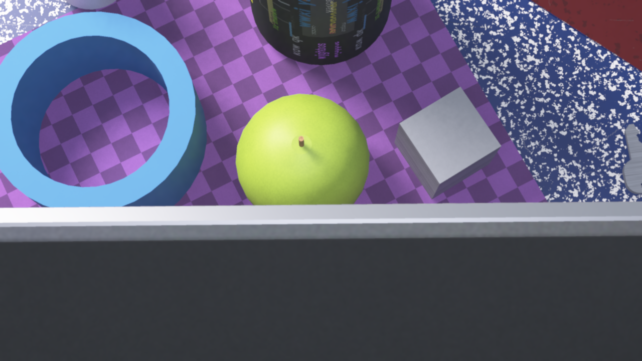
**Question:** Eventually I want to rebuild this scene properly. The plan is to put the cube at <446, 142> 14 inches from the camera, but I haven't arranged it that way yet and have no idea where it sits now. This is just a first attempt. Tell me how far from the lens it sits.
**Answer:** 18.9 inches

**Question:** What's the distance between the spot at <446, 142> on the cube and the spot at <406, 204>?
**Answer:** 6.4 inches

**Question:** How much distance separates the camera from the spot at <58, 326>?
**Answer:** 14.3 inches

